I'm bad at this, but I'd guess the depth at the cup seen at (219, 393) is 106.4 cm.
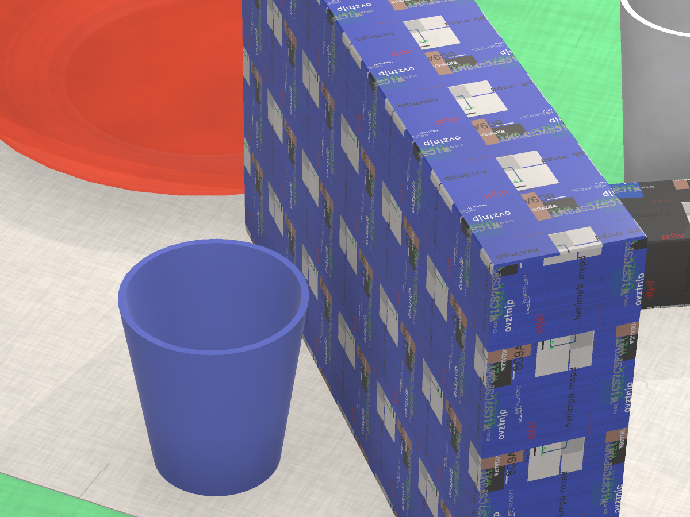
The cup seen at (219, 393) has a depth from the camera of 103.1 cm.
